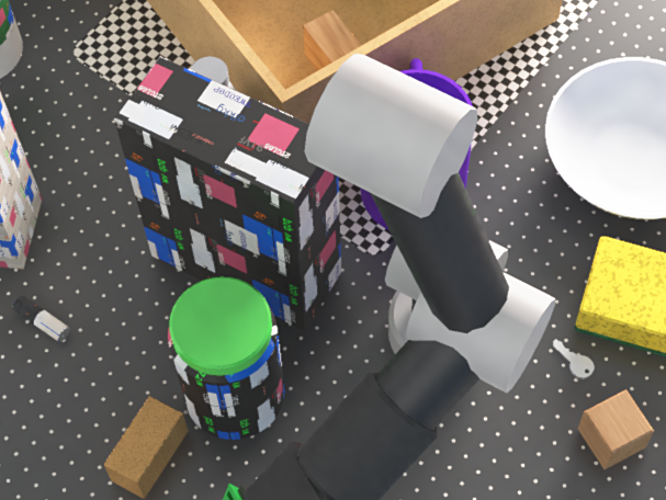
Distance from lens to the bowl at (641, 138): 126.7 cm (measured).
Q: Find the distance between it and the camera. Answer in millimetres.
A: 1267 mm
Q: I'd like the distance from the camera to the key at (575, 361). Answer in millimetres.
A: about 1169 mm
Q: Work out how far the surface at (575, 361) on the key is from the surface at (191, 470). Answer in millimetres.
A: about 318 mm
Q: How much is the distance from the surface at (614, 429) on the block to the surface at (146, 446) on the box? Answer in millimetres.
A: about 356 mm
